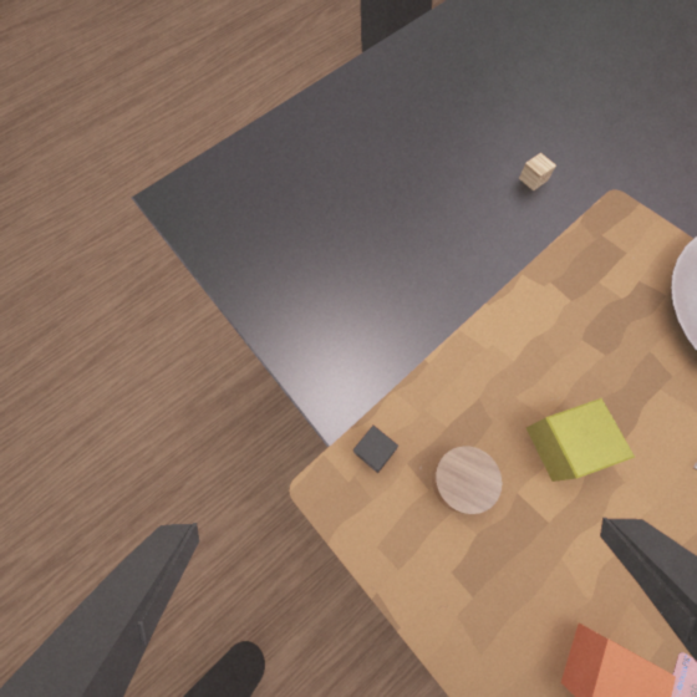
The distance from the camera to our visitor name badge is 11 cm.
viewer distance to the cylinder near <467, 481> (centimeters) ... 32.2
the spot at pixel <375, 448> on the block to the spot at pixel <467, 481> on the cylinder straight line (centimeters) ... 7.4
